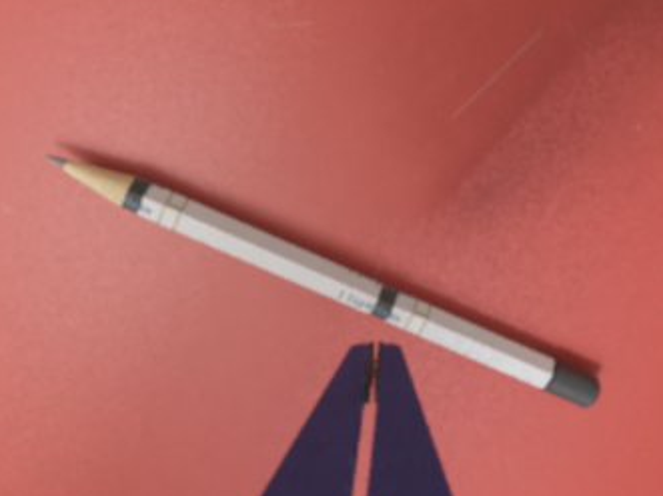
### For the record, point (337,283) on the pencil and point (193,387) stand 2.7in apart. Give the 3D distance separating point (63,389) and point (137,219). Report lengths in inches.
2.8in

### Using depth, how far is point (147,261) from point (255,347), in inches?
1.7in

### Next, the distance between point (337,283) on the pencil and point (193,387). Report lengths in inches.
2.7in

